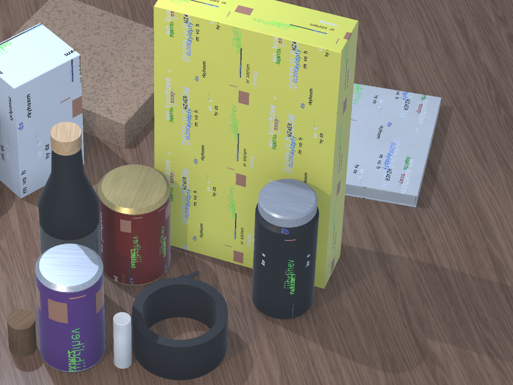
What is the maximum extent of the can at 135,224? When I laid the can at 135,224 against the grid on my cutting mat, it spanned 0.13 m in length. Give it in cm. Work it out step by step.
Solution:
Physical size = 13.0 cm, as given
No estimate is needed, so the answer is 13.0 cm.
